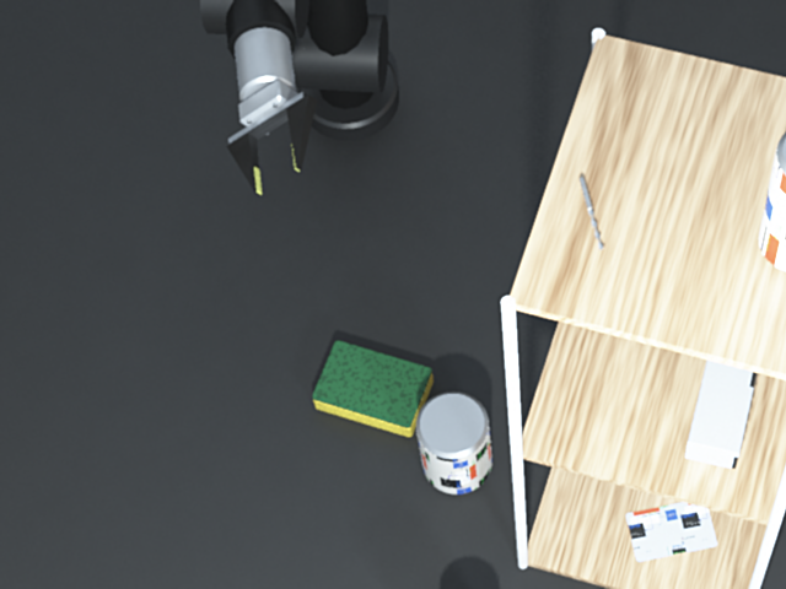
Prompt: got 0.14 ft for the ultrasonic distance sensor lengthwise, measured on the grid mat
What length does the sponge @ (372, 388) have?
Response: I'd put the sponge @ (372, 388) at 0.4 ft.

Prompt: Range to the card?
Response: 6.2 ft.

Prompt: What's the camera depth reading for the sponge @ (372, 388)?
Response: About 6.4 ft from the camera.

